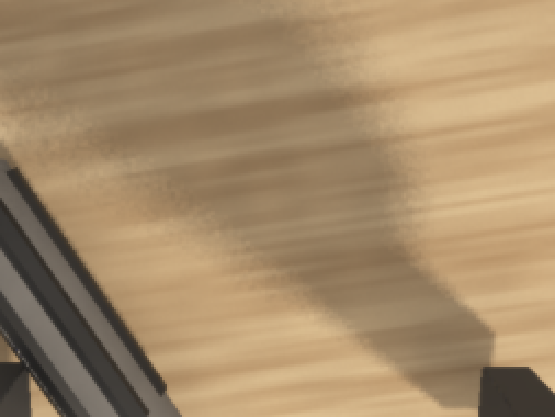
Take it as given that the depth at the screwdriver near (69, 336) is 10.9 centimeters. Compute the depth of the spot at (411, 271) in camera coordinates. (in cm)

Around 12.5 centimeters

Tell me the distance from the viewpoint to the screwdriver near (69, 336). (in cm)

10.9 centimeters

